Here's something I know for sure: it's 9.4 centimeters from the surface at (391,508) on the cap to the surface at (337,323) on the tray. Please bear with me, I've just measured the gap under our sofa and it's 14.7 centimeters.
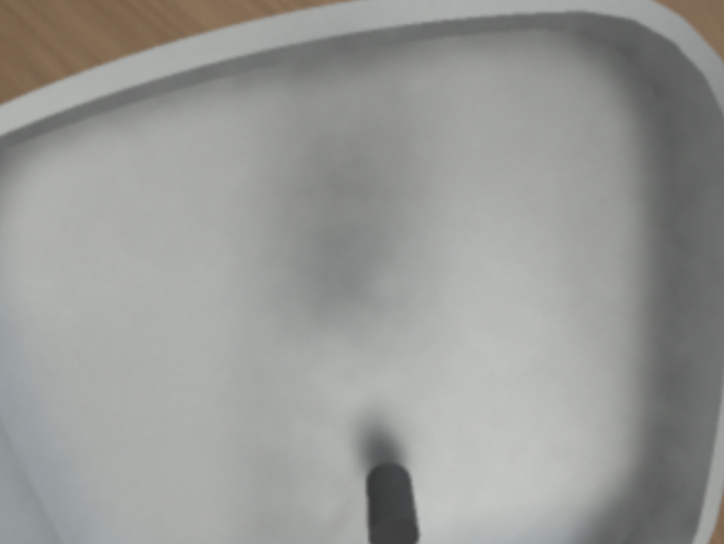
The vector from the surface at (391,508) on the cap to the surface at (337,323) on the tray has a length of 9.4 centimeters.
